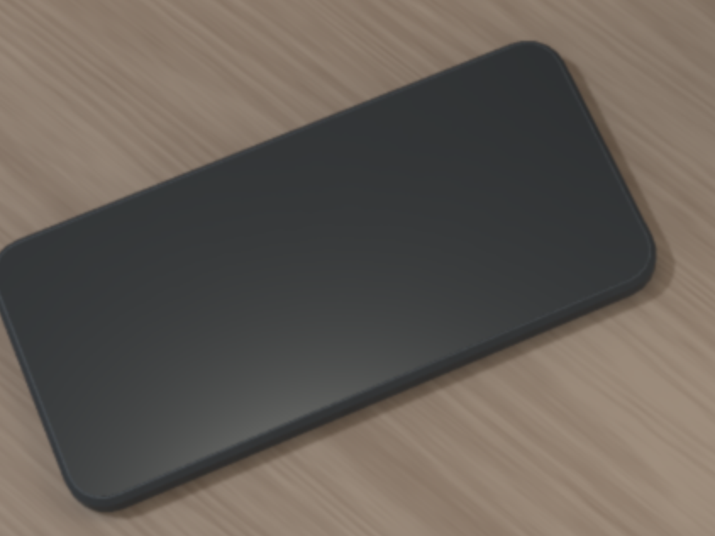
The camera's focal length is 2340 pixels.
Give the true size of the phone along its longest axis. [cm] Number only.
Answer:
15.7
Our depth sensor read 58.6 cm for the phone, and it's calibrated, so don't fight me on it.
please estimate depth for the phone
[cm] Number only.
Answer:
58.6
